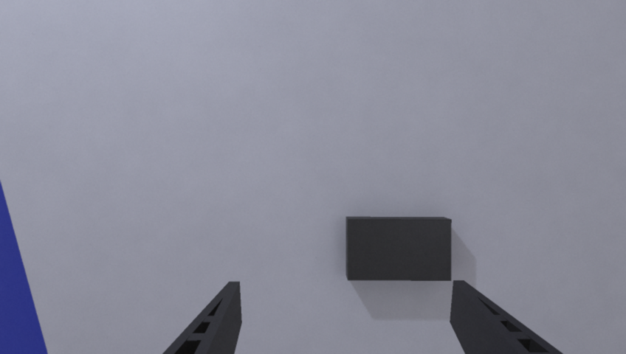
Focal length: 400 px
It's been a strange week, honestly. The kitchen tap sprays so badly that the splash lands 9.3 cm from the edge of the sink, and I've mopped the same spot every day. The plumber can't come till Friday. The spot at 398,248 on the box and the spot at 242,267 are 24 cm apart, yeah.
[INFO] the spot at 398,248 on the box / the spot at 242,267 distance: 24 cm
